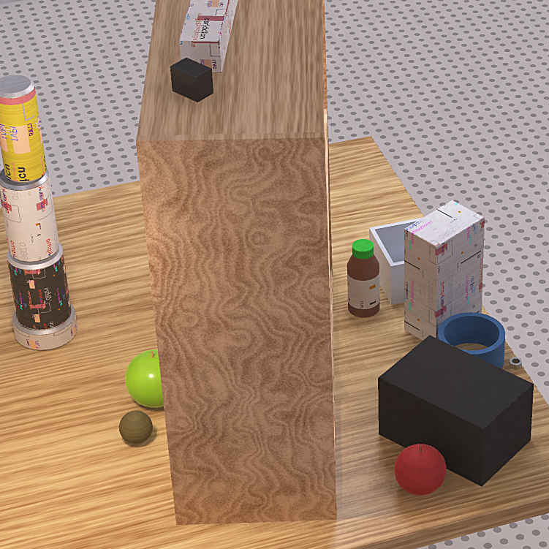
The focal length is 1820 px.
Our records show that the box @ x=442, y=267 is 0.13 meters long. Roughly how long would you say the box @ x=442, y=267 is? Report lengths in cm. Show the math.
True span ≈ 13.0 cm, as given
No estimate is needed, so the answer is 13.0 cm.
